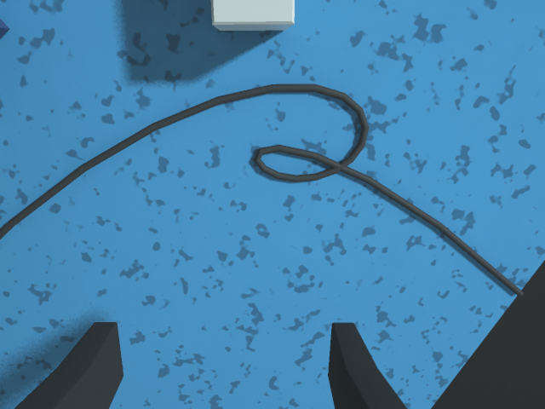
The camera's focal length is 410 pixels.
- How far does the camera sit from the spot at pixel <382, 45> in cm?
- 19.4 cm
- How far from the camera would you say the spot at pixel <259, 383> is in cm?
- 26 cm
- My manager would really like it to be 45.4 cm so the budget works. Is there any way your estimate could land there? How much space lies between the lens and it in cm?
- 26 cm
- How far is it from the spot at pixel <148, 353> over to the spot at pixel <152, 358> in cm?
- 0.4 cm
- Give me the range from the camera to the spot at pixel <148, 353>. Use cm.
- 24.8 cm
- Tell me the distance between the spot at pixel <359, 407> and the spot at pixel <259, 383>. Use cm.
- 18.3 cm
